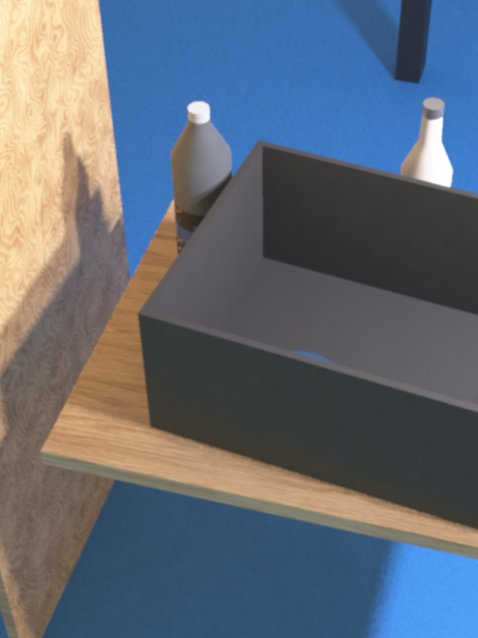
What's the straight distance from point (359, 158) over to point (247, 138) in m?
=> 0.3
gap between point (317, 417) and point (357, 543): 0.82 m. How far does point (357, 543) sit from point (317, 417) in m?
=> 0.82
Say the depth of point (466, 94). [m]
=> 3.4
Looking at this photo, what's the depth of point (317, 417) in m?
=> 1.58
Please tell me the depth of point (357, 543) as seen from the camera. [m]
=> 2.33
